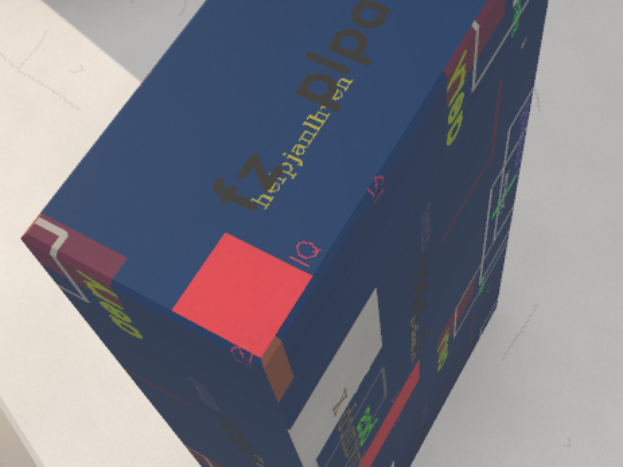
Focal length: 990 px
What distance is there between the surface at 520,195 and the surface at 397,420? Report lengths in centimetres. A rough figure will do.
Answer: approx. 11 cm
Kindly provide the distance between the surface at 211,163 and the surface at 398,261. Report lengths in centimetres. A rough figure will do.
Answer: approx. 4 cm
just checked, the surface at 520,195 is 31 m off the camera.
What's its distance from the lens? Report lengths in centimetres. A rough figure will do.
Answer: I think there's been a mix-up: it looks like 31 cm, not 31 m.
